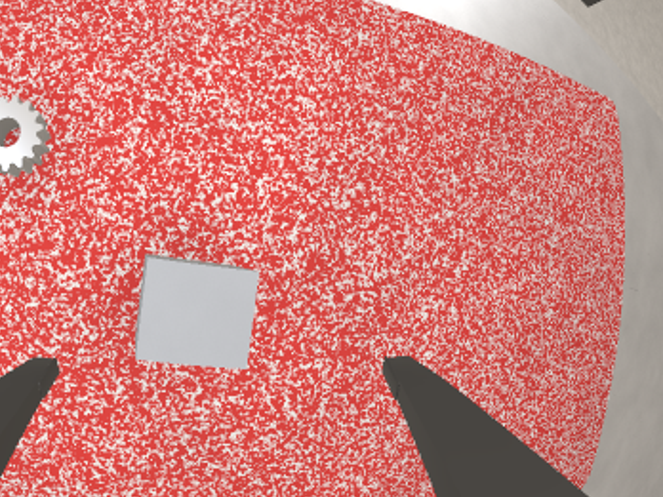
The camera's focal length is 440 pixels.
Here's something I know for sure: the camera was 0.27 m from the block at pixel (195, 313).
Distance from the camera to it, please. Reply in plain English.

It's 0.27 m away.

